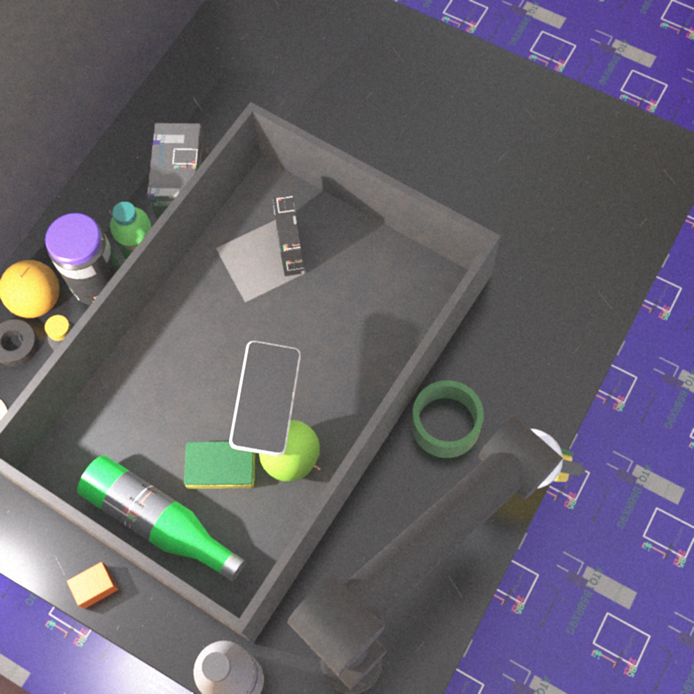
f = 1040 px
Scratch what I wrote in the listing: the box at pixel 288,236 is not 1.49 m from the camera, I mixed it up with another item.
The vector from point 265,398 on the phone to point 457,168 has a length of 0.48 m.
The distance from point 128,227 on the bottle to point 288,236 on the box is 0.22 m.
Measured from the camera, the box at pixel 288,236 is 1.42 m away.
